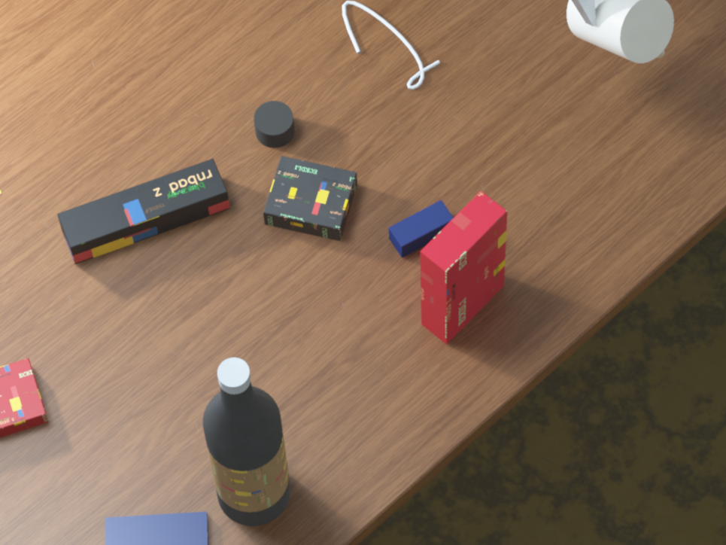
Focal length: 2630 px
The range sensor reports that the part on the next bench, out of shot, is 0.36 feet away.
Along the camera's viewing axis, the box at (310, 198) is 9 feet out.
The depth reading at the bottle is 8 feet.
